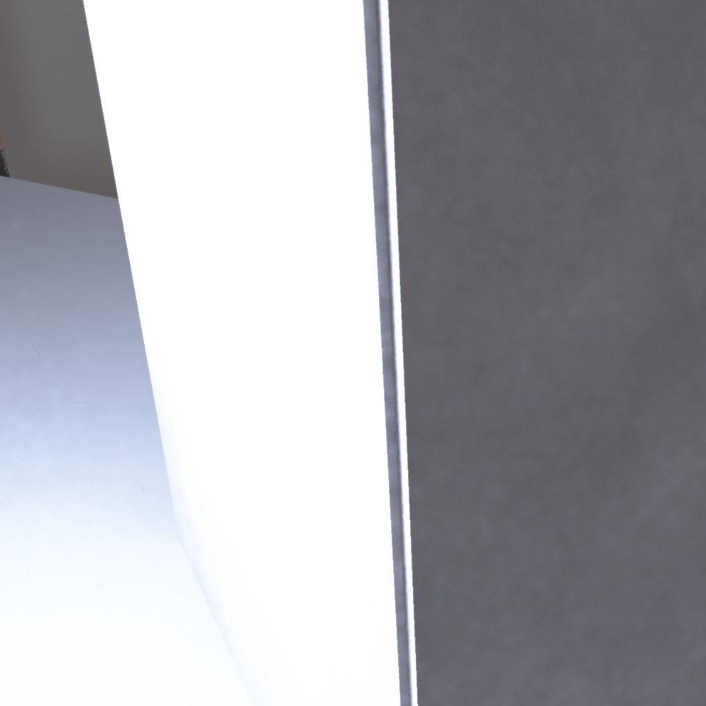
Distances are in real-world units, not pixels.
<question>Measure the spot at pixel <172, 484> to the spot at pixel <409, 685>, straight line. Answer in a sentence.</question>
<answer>Going straight from the spot at pixel <172, 484> to the spot at pixel <409, 685> covers 18.9 in.</answer>
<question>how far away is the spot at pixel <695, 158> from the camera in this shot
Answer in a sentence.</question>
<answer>The camera is separated from the spot at pixel <695, 158> by 13.2 in.</answer>
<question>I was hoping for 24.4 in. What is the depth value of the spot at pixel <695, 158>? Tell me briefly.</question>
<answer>The depth of the spot at pixel <695, 158> is 13.2 in.</answer>
